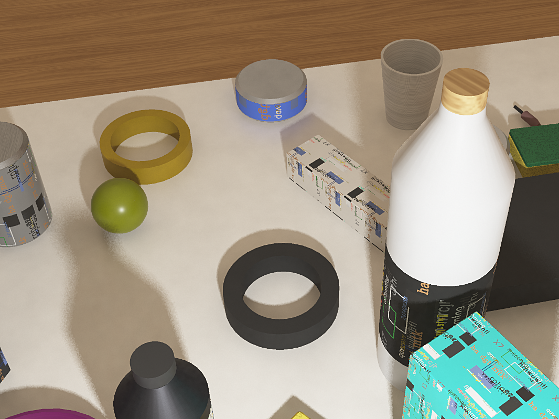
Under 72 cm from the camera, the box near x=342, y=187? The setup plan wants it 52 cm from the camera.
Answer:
nope
